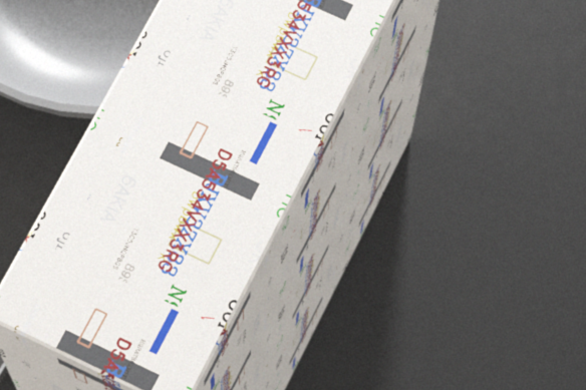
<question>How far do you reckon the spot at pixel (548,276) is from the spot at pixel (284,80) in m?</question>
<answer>0.231</answer>
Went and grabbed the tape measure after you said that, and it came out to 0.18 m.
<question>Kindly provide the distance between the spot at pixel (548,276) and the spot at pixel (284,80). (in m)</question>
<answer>0.18</answer>
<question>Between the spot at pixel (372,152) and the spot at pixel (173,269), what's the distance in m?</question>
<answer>0.118</answer>
